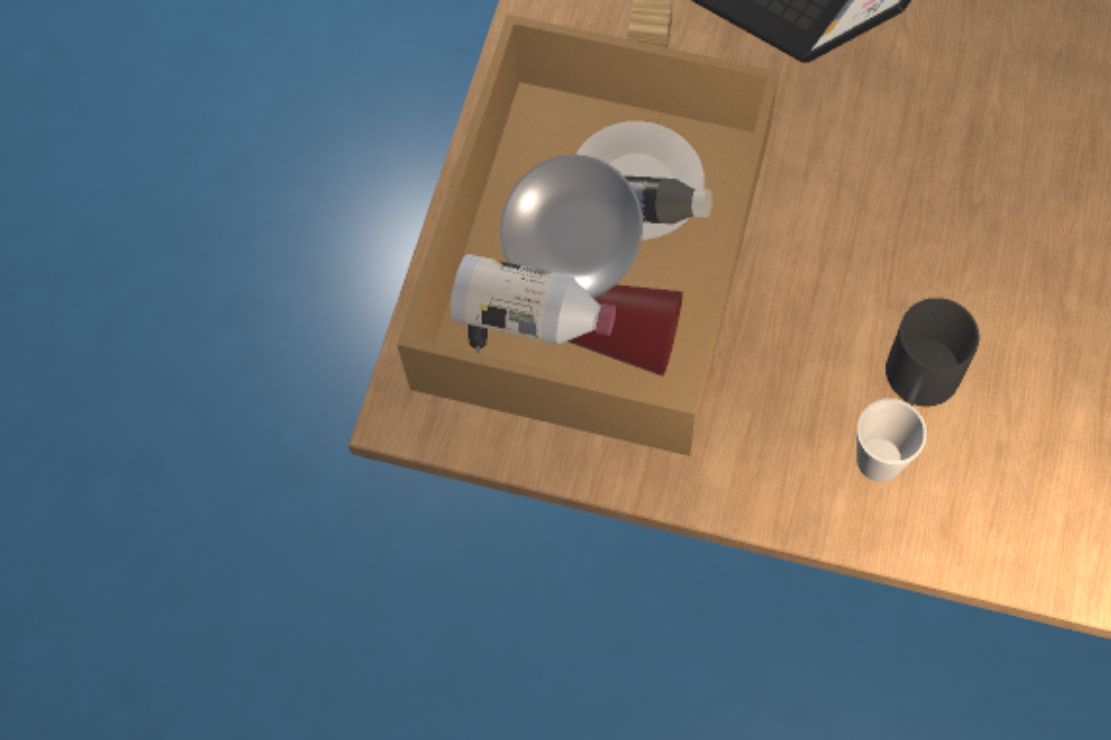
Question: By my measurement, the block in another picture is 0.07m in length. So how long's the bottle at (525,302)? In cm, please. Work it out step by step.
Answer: Distance ≈ 163.0 cm
Edge pixels: (453, 285), (612, 321)
Span in pixels = sqrt((612 - 453)^2 + (321 - 285)^2) = 163 px
Focal length ≈ 1670 px
Physical span = distance * span in pixels / focal length = 163.0 * 163 / 1670 = 15.9 cm
